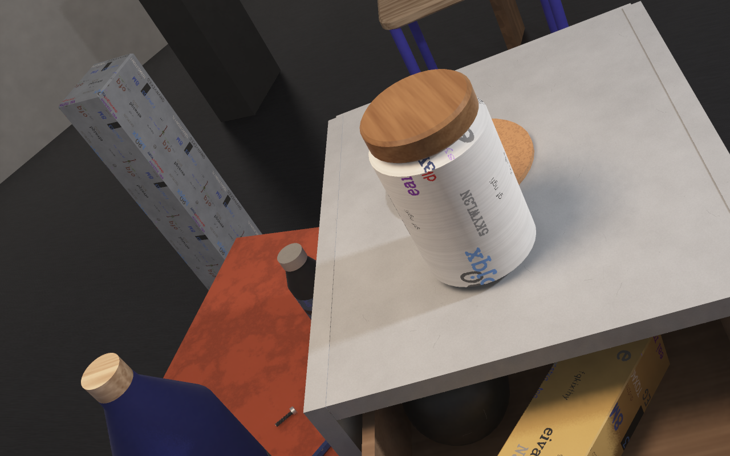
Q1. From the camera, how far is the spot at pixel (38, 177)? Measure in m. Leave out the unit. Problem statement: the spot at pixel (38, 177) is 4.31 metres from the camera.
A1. 4.31

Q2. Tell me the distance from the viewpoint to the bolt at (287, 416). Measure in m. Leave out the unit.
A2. 1.089

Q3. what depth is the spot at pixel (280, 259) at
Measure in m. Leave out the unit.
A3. 1.087

